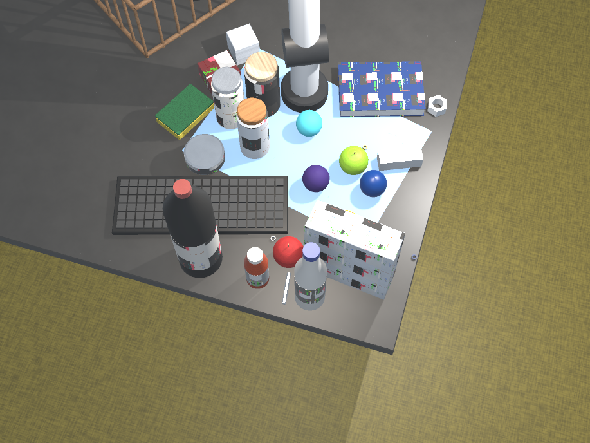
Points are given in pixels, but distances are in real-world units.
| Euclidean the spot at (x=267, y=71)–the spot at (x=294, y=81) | 0.3 ft |
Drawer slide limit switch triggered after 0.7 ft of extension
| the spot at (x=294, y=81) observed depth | 6 ft |
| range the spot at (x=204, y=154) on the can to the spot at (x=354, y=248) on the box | 1.4 ft |
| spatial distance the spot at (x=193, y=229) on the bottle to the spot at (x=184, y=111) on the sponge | 1.4 ft |
